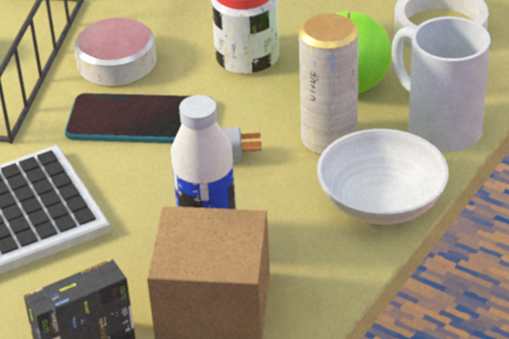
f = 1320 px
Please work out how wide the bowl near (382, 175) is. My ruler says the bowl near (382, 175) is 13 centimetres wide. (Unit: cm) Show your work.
Actual size = 13.0 cm, as given
Answer: 13.0 cm
